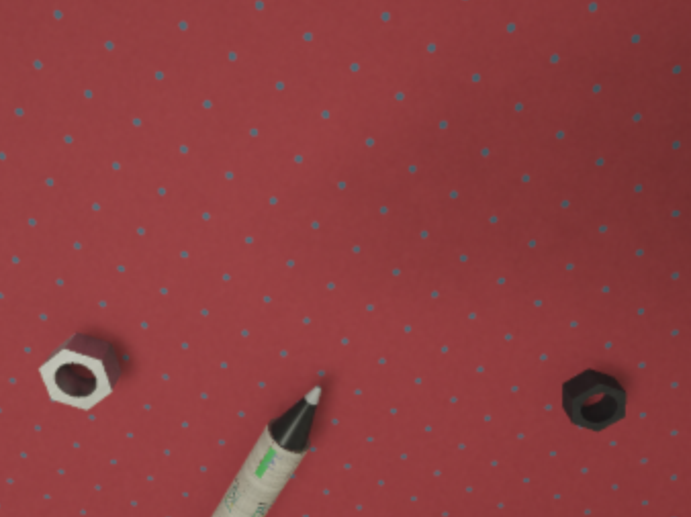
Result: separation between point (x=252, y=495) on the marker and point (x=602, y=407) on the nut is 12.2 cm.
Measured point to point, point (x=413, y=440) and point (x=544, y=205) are 9.4 cm apart.
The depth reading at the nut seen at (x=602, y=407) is 20.5 cm.
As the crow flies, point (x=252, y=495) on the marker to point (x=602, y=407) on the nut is 12.2 cm.
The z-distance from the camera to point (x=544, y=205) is 17.9 cm.
